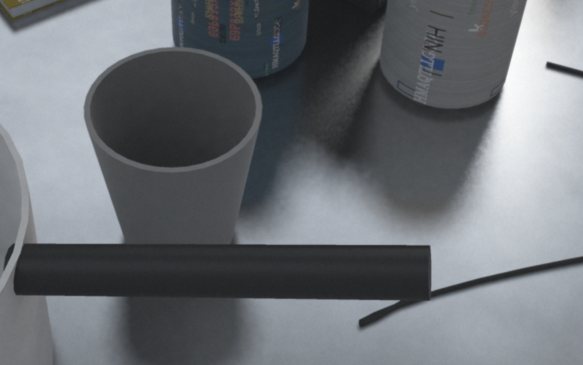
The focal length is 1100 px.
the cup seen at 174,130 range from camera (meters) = 0.598
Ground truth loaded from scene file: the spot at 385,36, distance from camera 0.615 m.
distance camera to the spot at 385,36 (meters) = 0.615
